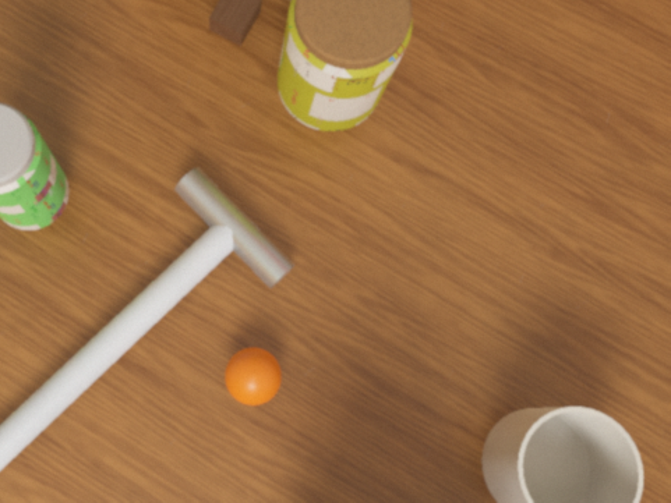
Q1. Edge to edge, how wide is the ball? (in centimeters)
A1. 4.2

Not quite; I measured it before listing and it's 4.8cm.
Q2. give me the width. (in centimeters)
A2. 4.8

